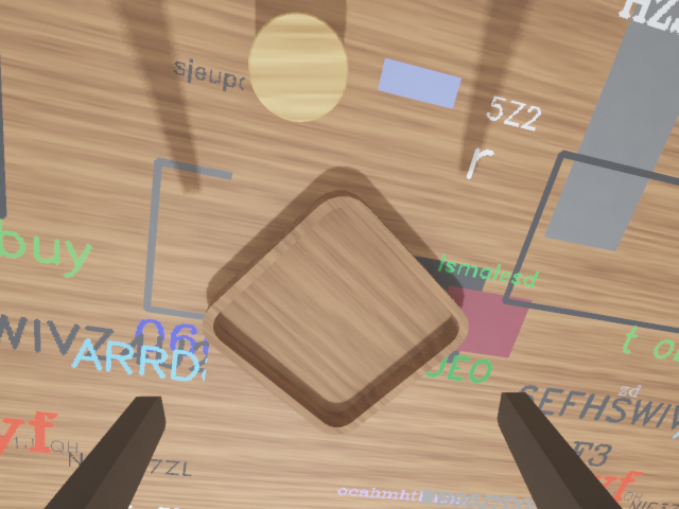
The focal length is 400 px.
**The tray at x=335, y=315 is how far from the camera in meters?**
0.203

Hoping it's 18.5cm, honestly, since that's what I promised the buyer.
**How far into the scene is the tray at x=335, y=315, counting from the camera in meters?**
0.203

